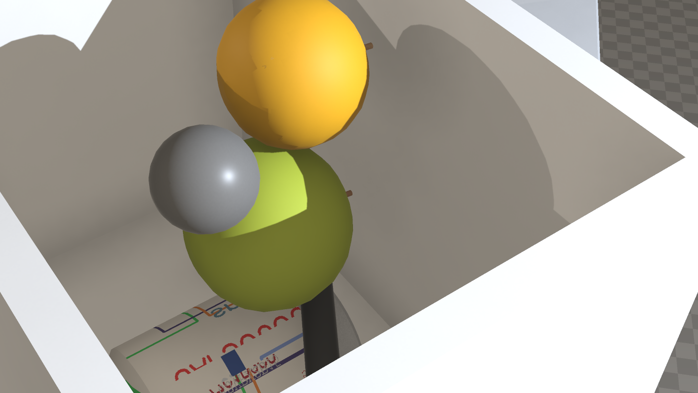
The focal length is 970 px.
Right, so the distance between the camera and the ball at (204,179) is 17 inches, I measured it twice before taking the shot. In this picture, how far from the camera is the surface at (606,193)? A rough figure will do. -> 17 inches
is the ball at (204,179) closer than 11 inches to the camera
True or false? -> false
